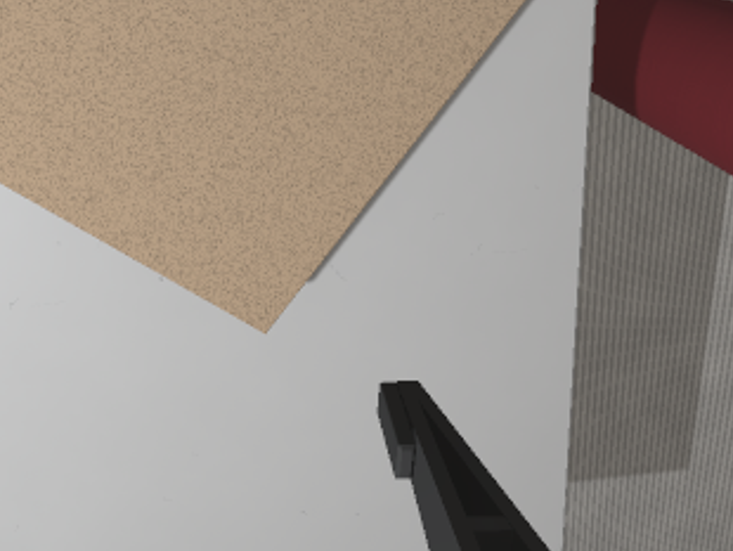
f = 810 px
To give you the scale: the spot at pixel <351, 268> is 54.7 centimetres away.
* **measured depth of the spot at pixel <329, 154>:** 44.2 centimetres
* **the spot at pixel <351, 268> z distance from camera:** 54.7 centimetres
